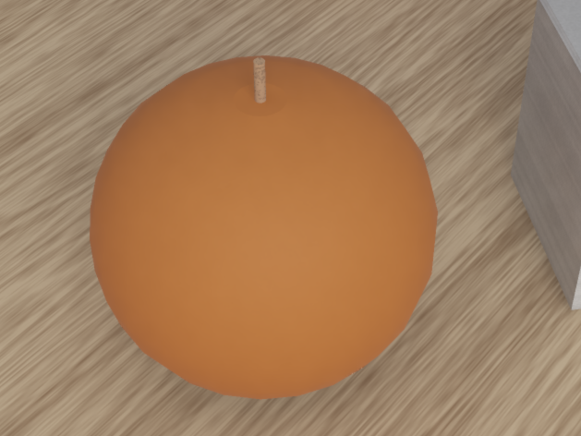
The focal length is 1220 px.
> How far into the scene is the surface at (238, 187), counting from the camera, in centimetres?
25.4 cm.
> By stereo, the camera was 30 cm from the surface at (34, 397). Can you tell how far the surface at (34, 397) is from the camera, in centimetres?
30 cm.
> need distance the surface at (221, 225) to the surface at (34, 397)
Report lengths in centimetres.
8.1 cm.
